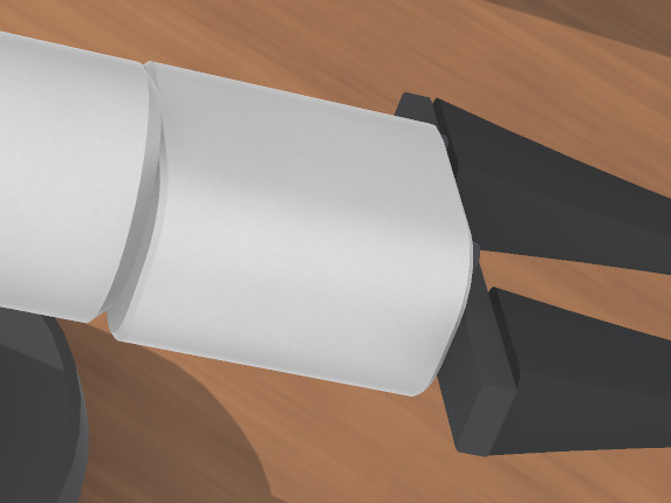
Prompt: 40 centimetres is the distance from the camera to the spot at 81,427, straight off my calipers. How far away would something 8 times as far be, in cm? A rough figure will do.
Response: 320 centimetres.

